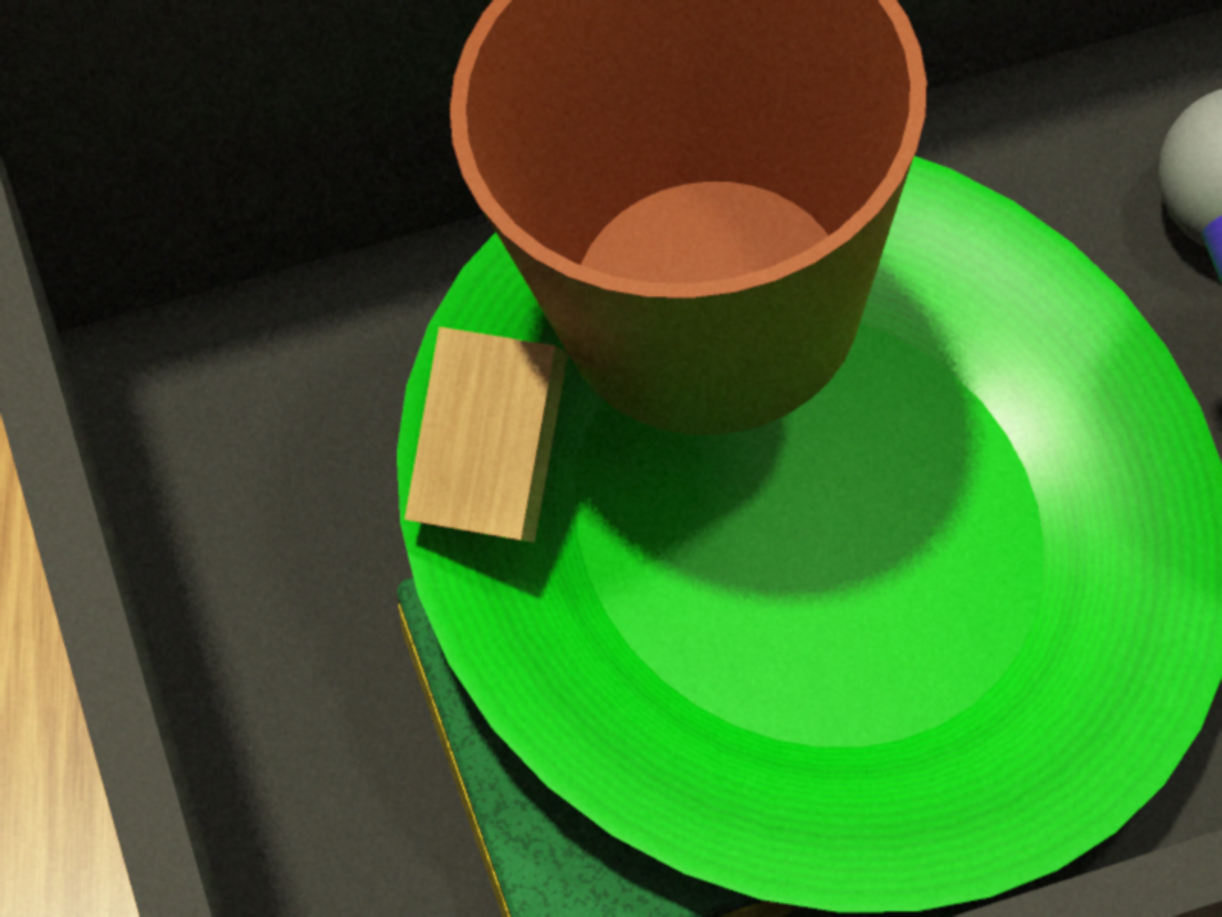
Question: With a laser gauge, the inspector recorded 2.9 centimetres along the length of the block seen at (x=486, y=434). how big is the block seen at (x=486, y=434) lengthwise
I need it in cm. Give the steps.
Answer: Actual span = 2.9 cm (your figure)
There's nothing to calculate: the length is 2.9 cm.
